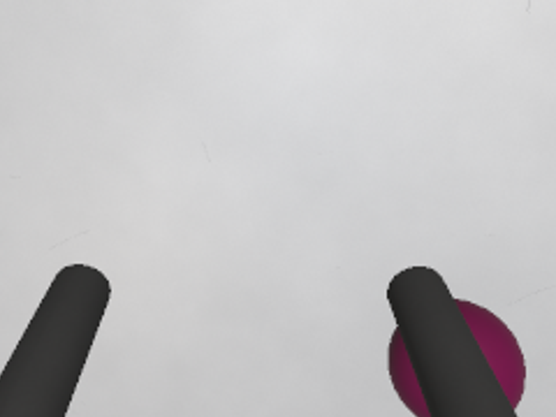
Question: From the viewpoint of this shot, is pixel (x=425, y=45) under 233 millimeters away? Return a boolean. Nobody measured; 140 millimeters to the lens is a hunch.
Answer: True

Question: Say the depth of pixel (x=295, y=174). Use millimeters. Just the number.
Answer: 187

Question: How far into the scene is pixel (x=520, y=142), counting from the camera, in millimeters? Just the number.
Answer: 186

